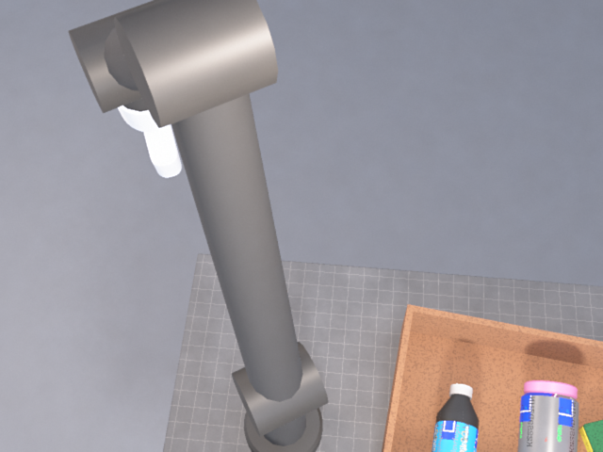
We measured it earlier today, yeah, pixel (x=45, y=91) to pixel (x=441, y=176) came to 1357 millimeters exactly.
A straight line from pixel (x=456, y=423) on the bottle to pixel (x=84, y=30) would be 836 millimeters long.
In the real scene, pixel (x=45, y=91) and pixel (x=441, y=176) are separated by 1357 millimeters, point to point.
